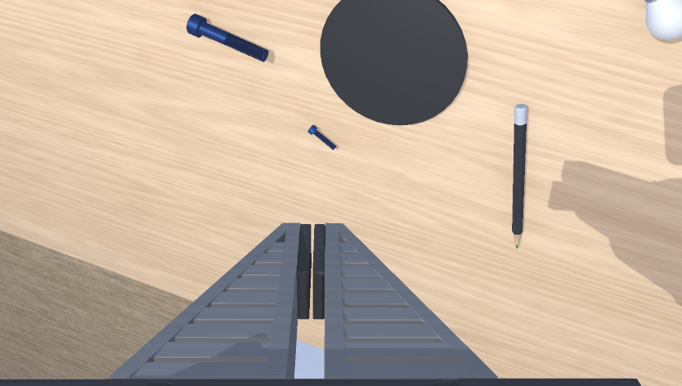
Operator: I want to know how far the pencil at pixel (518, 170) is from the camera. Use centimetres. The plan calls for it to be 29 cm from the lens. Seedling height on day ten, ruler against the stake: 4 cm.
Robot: 37.4
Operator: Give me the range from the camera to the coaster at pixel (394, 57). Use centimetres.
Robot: 35.4
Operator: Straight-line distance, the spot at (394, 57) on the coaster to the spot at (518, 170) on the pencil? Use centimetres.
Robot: 12.1
